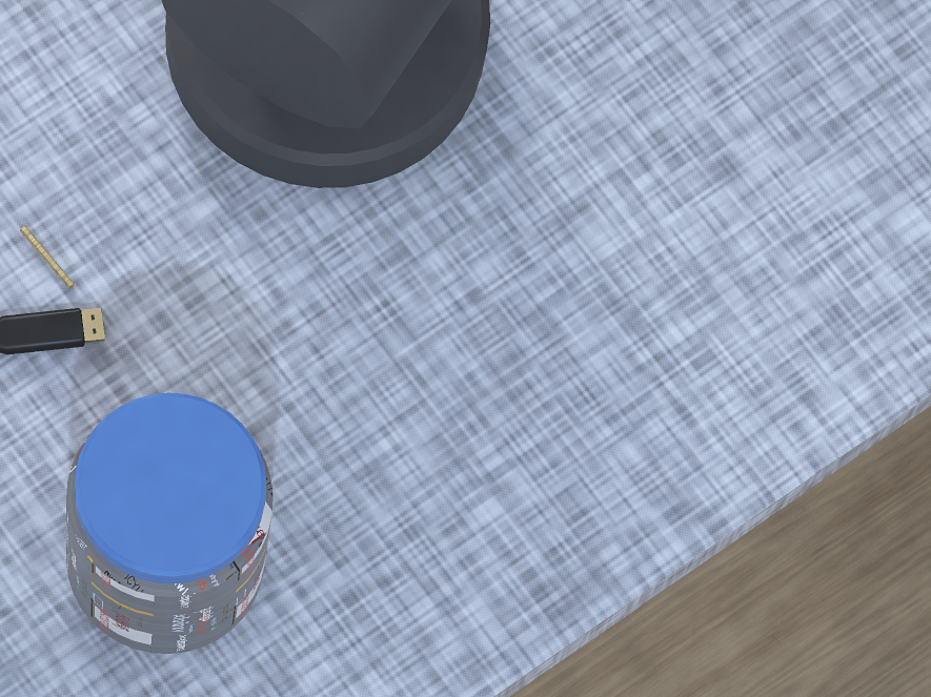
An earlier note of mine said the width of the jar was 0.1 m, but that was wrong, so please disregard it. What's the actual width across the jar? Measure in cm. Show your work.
Distance ≈ 197.6 cm
Opposite edges: (66, 523), (269, 523)
Apparent size = 269 - 66 = 203 px
Focal length ≈ 4950 px
Physical size = distance * apparent size / focal length = 197.6 * 203 / 4950 = 8.1 cm
